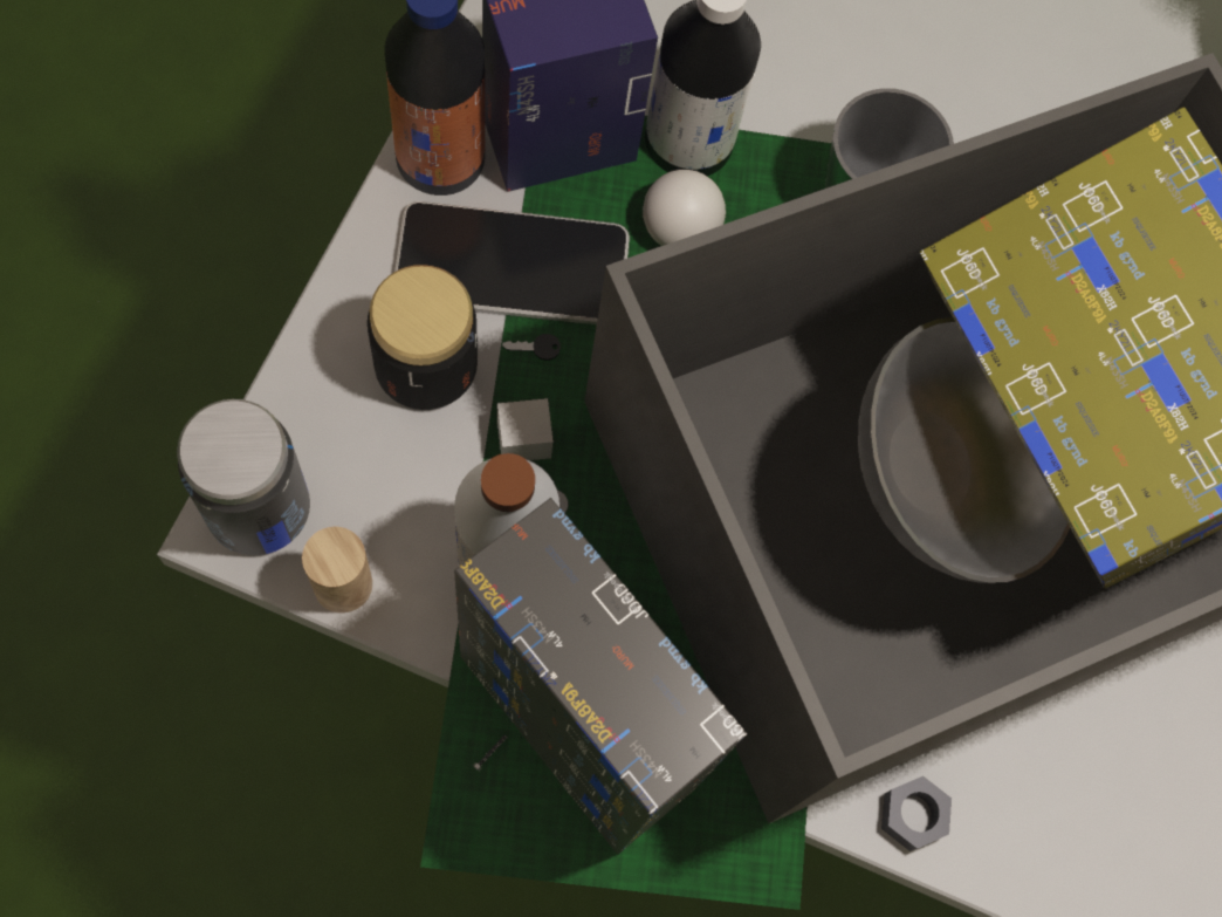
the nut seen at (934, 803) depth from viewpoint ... 41in.
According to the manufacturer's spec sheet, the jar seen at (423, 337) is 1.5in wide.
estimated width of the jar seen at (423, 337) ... 1.5in.
